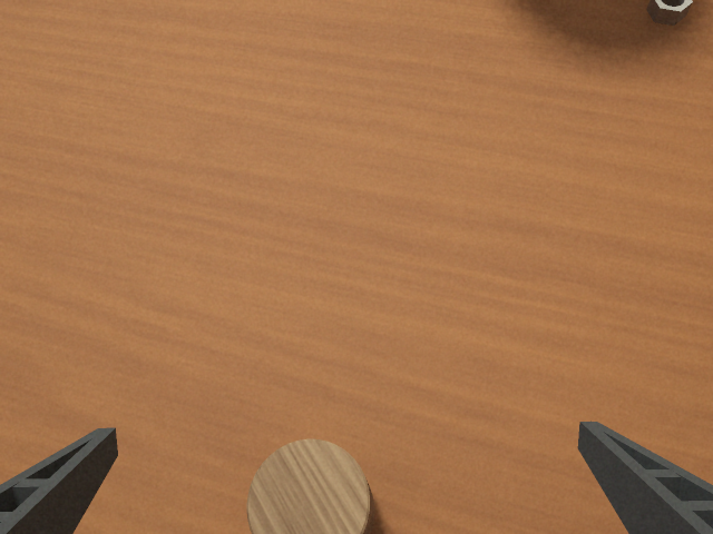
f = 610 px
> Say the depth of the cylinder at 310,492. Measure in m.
Estimated at 0.144 metres.
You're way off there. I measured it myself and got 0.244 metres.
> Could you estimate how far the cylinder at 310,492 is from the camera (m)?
The depth is 0.244 metres.
